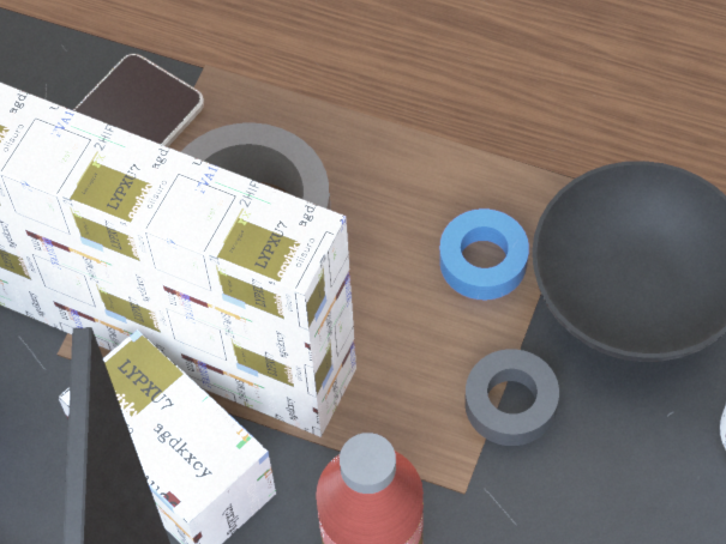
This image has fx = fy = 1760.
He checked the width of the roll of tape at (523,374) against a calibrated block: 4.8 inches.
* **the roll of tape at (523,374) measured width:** 4.8 inches
